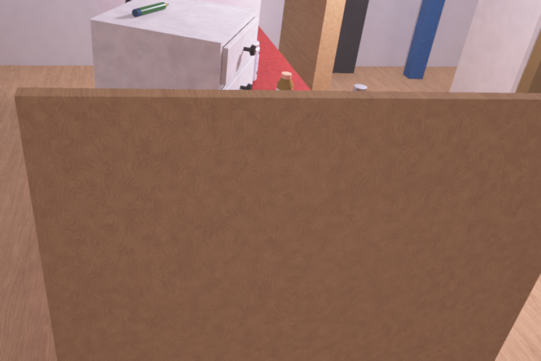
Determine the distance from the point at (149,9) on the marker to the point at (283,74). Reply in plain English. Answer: Measured in 3D, the distance from the point at (149,9) on the marker to the point at (283,74) is 46.7 centimeters.
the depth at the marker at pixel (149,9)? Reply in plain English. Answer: The distance from the camera to the marker at pixel (149,9) is 115.9 centimeters.
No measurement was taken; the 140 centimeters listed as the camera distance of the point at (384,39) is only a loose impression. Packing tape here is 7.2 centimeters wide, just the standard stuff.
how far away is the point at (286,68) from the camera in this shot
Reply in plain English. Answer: The range from the camera to the point at (286,68) is 188.4 centimeters.
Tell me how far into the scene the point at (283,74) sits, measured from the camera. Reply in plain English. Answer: The camera depth at the point at (283,74) is 149.4 centimeters.
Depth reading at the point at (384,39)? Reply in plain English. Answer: The distance between the lens and the point at (384,39) is 440.8 centimeters.
